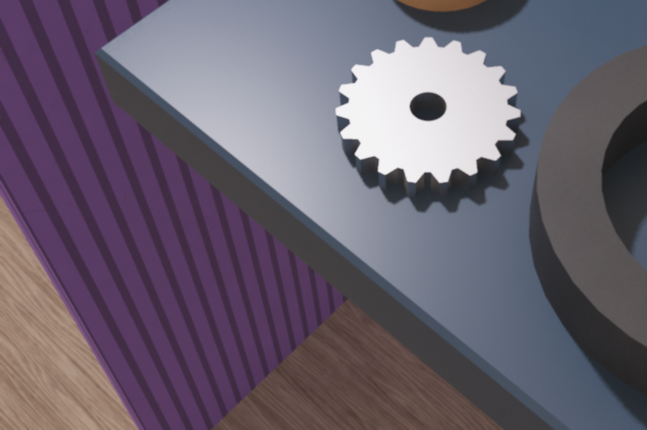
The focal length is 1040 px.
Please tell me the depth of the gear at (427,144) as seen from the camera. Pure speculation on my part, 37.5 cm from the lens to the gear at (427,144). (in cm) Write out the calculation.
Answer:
Real size ≈ 5.4 cm
Endpoints: (341, 106), (517, 130)
Size in pixels = √((517 - 341)² + (130 - 106)²) = 178 px
Distance from the camera = focal length × real size / size in pixels = 1040 × 5.4 / 178 = 31.6 cm
